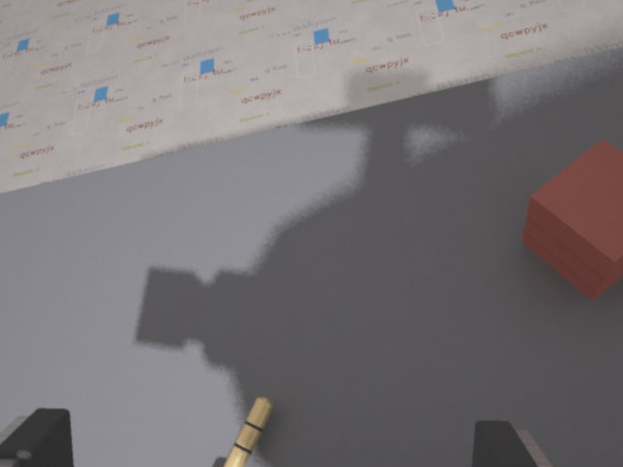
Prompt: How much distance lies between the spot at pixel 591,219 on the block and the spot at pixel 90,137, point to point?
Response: ~124.5 centimetres

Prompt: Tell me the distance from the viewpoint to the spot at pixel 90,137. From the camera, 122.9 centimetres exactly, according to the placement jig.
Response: 122.9 centimetres

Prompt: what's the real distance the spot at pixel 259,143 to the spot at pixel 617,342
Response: ~16.2 centimetres

